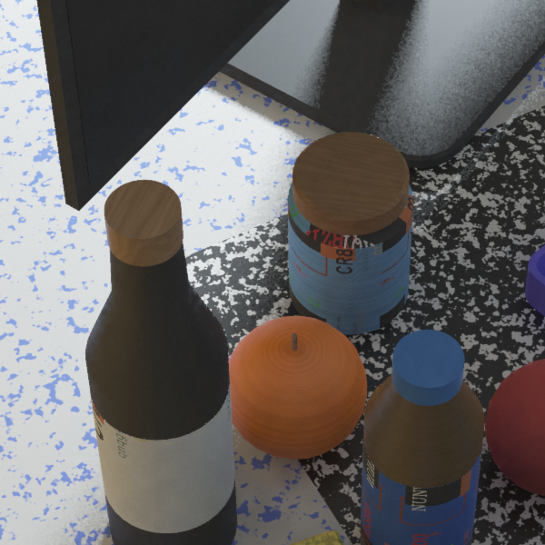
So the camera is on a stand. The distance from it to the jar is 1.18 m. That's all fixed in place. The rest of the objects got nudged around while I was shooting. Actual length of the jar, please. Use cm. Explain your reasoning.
Depth ~ 118.0 cm (given)
Edges: (350, 132), (350, 333)
Size in the image = 333 - 132 = 201 px
Focal length ~ 2140 px
Physical size = depth * size in the image / focal length = 118.0 * 201 / 2140 = 11.1 cm
